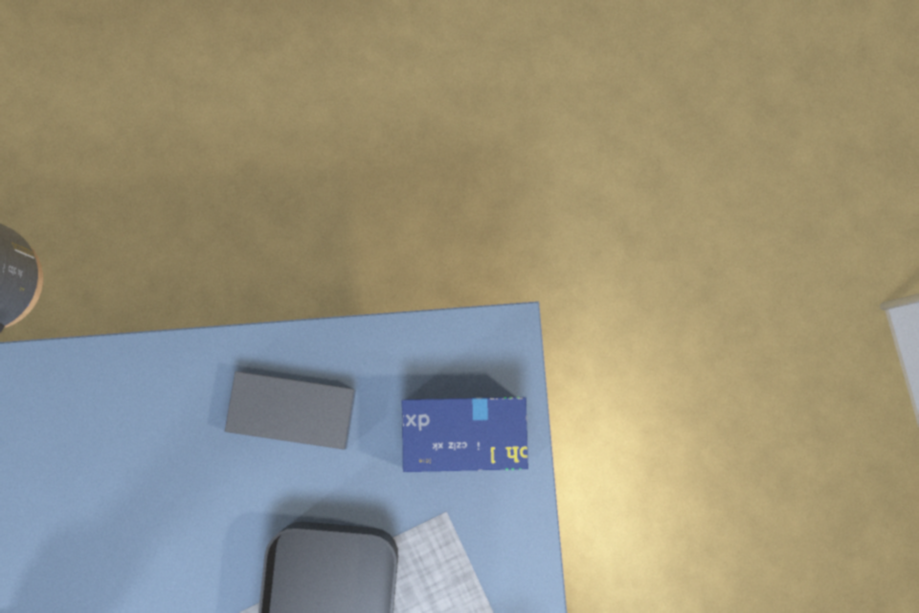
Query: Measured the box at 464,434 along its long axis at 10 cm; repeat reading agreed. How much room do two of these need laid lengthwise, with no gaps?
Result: Going by the figure you gave, it's 20 cm.
